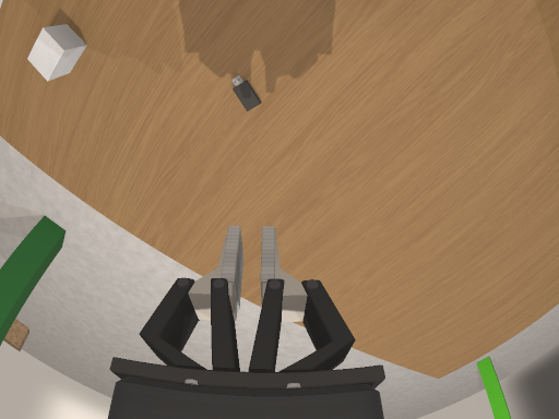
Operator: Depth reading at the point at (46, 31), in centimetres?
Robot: 15.3
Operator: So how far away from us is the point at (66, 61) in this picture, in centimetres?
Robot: 18.3
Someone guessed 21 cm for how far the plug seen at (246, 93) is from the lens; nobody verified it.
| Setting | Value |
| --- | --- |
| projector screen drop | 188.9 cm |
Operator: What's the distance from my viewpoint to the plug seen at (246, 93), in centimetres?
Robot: 22.2
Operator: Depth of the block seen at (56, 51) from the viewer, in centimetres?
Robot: 16.5
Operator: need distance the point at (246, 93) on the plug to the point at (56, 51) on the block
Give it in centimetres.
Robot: 17.3
